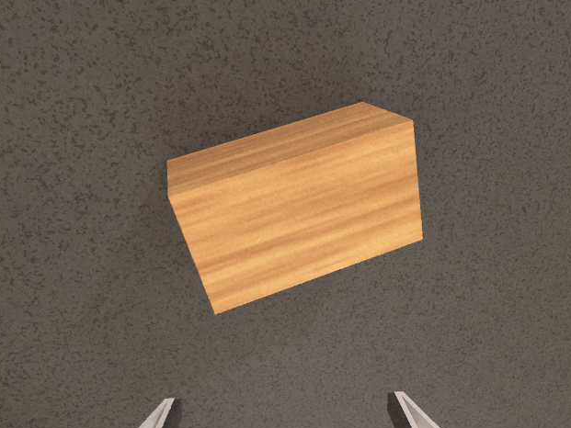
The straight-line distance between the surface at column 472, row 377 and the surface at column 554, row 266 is 9.6cm.
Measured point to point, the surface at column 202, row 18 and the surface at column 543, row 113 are 18.2cm apart.
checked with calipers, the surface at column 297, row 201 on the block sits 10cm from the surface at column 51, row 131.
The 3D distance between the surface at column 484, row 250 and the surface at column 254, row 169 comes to 17.2cm.
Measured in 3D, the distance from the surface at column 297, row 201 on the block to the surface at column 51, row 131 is 10cm.
